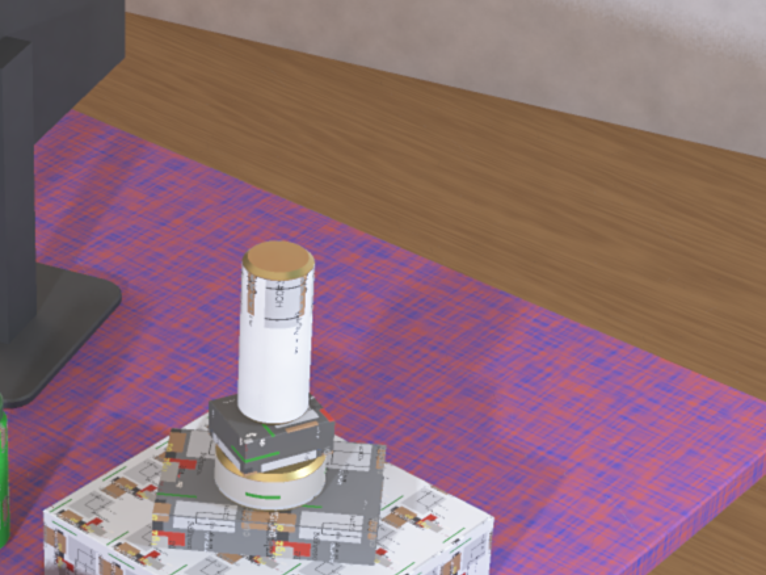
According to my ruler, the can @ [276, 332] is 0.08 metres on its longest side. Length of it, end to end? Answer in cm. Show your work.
Real span = 8.0 cm (your figure)
No estimate is needed, so the answer is 8.0 cm.
